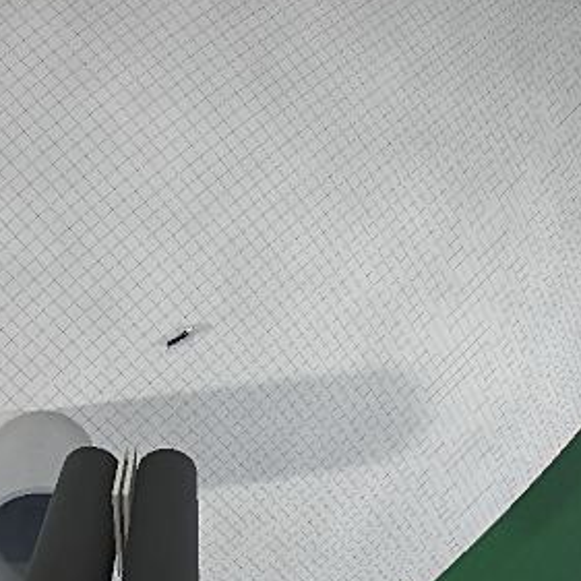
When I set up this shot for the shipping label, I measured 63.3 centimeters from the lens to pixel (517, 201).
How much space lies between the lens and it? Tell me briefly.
Based on your figure, 63.3 centimeters.
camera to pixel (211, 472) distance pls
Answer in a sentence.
The camera is 53.1 centimeters from pixel (211, 472).
